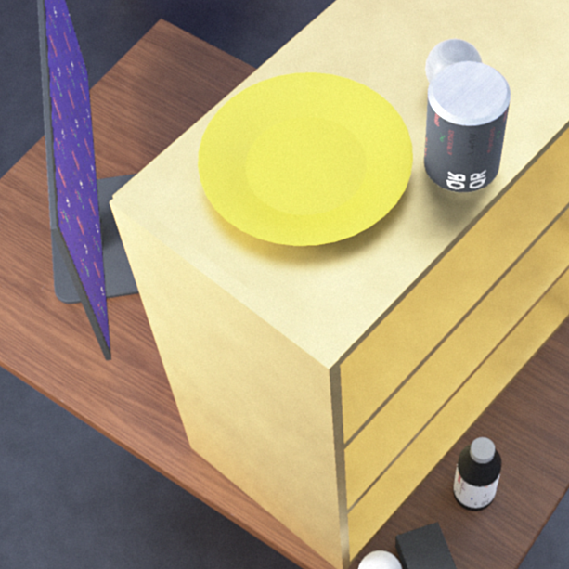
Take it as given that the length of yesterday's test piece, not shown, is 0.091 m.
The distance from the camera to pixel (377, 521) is 1.576 m.
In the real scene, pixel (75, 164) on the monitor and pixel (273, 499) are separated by 0.517 m, point to point.
